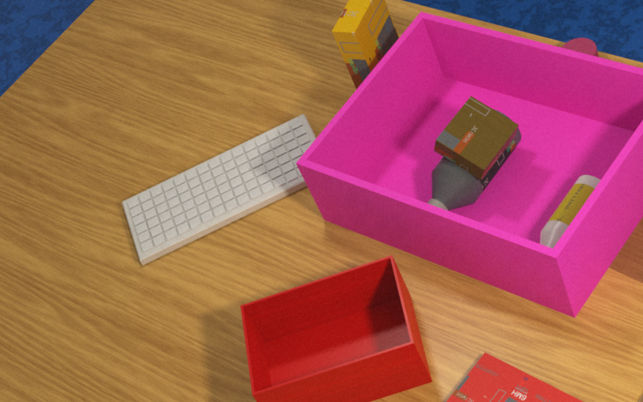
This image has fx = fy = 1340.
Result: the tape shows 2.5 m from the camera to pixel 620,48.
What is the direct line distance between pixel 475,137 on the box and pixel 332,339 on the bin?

0.27 m

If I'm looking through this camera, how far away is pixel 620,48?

2.5 m

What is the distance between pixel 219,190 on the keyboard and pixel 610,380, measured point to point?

0.55 m

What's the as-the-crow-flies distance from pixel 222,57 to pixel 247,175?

0.25 m

